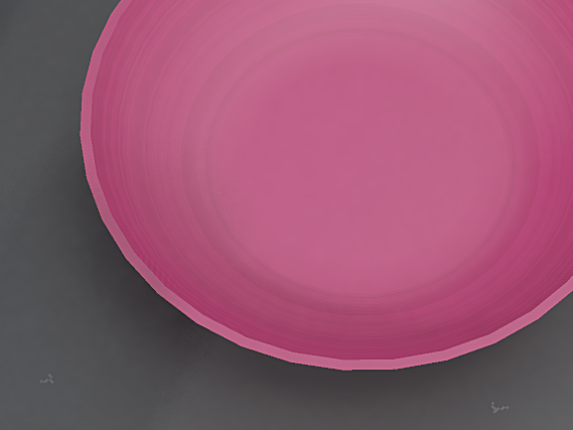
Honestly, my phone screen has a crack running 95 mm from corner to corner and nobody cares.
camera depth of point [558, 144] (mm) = 574
